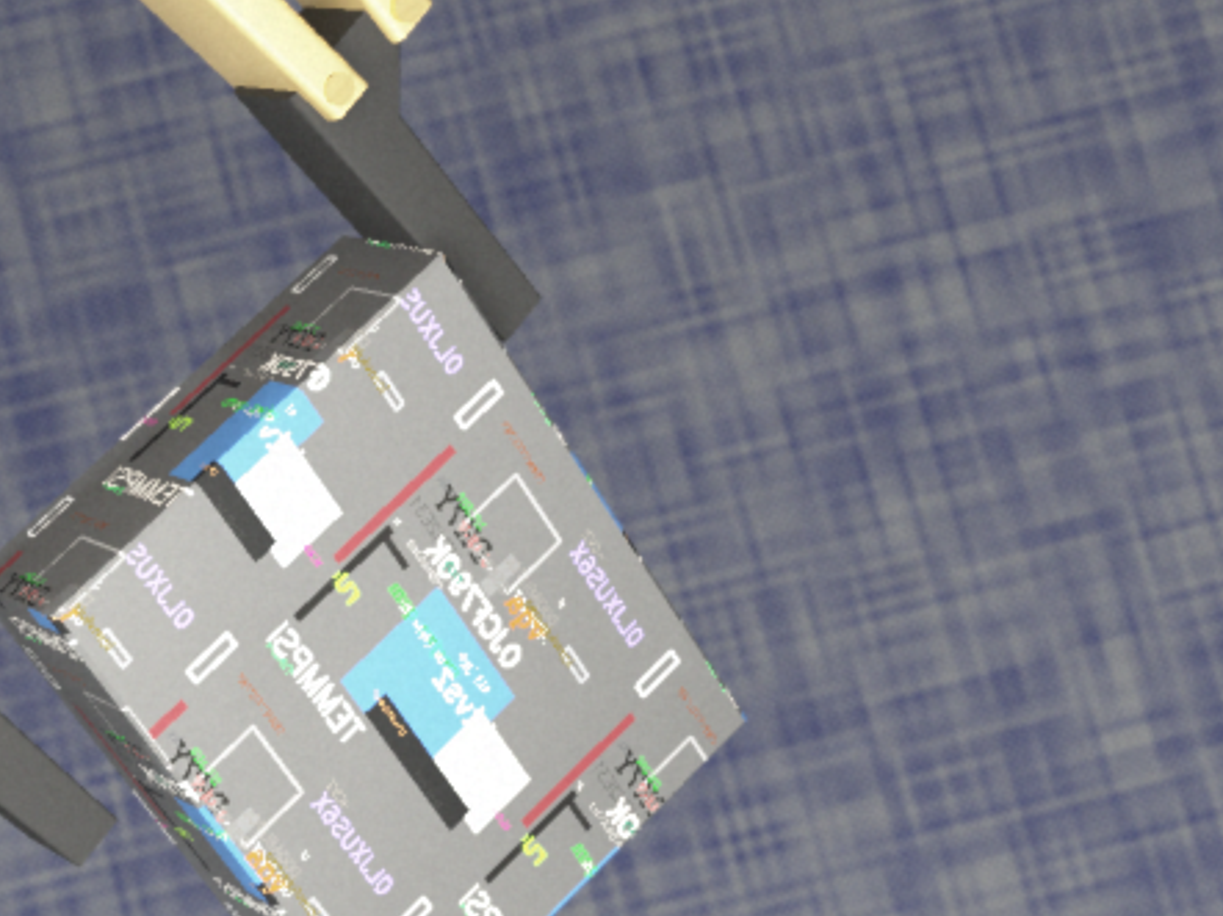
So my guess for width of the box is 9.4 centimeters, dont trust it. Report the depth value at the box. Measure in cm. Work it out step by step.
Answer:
Physical size ~ 7.8 cm
Endpoints: (156, 821), (592, 479)
Size in pixels = sqrt((592 - 156)**2 + (821 - 479)**2) = 554 px
Focal length ~ 3190 px
Depth = focal length * physical size / size in pixels = 3190 * 7.8 / 554 = 44.9 cm
